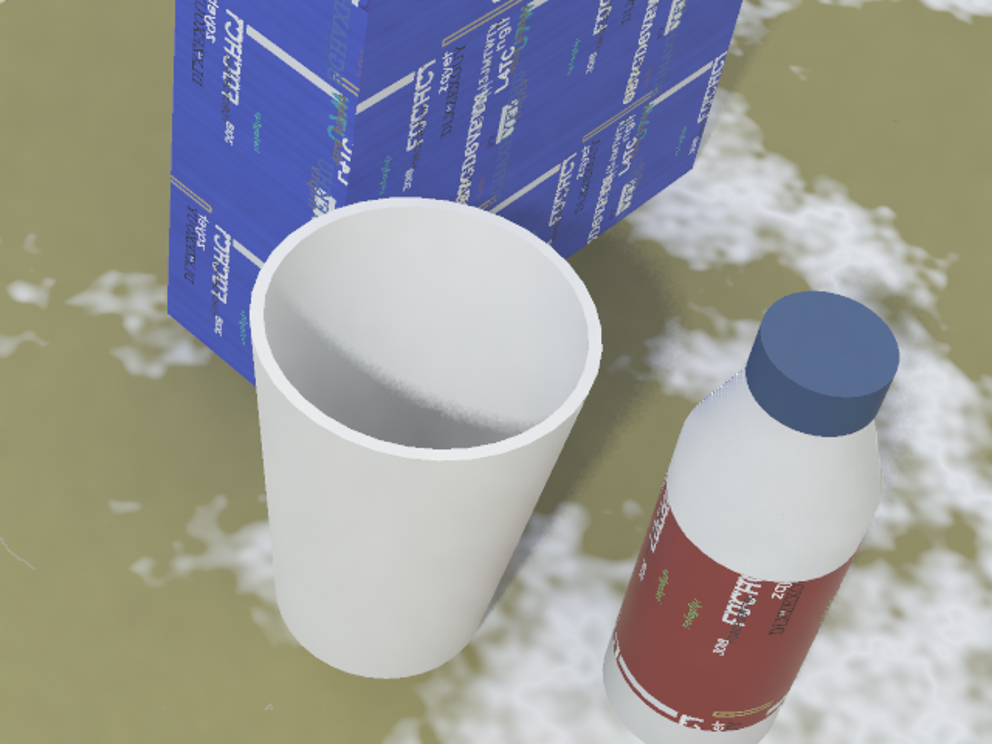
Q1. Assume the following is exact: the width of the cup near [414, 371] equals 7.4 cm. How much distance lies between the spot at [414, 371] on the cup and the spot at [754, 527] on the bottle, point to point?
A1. 11.1 cm

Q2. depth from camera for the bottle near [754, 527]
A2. 42.6 cm

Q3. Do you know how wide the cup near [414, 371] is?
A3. 7.4 cm

